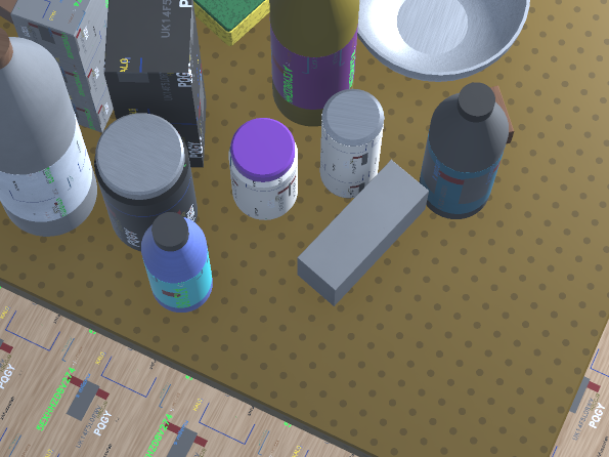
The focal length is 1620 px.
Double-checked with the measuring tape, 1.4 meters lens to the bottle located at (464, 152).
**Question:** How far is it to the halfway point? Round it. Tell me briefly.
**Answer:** Going by the figure you gave, it's 0.7 meters.

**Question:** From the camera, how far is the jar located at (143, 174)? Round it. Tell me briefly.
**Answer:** 1.4 meters.

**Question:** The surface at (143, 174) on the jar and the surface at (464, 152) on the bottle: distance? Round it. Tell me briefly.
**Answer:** I get 0.3 meters.

